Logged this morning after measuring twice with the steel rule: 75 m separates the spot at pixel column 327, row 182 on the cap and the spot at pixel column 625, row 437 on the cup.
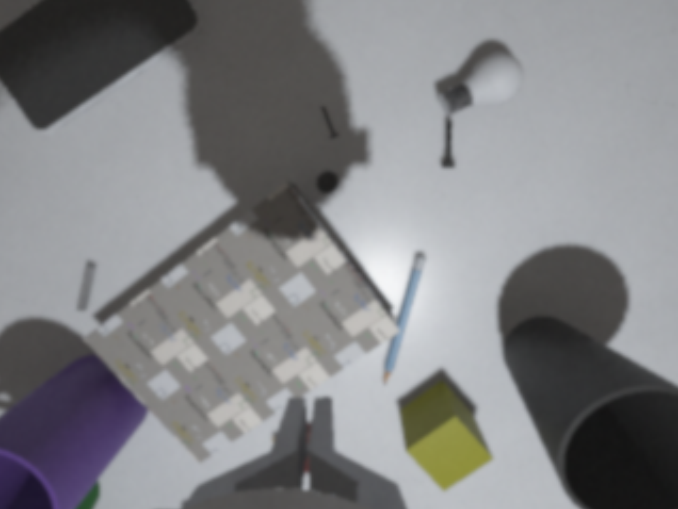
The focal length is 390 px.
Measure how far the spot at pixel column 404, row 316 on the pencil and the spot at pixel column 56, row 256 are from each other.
Just about 0.279 m.
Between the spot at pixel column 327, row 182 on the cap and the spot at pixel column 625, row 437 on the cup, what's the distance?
It looks closer to 0.256 m, so I'd double-check that 75 m.
